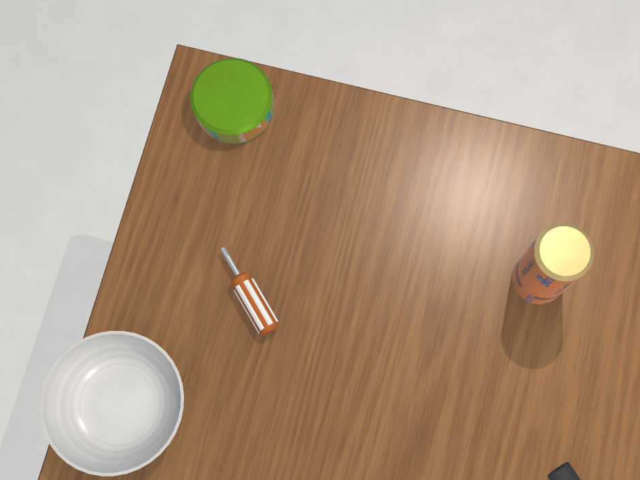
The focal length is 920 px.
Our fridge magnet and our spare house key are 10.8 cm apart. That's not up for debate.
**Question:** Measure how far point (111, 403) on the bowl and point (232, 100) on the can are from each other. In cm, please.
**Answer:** 32.7 cm

